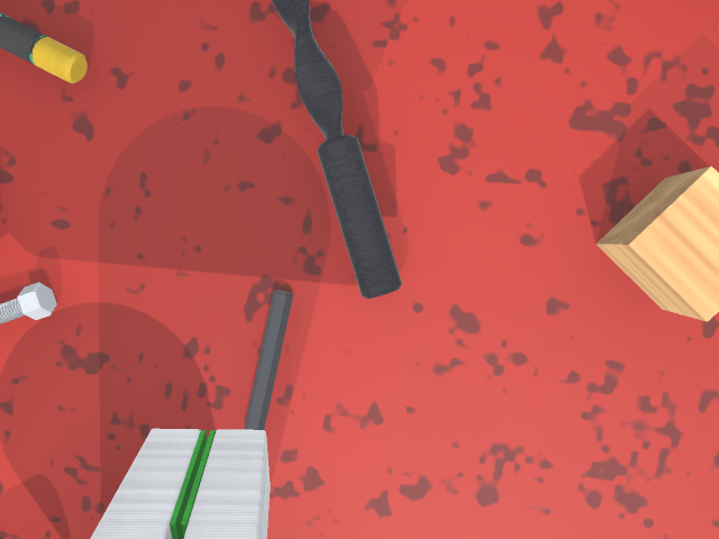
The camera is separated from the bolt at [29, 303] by 17.7 cm.
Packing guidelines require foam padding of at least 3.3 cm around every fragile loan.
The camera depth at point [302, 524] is 18.3 cm.
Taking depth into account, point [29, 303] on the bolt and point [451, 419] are 13 cm apart.
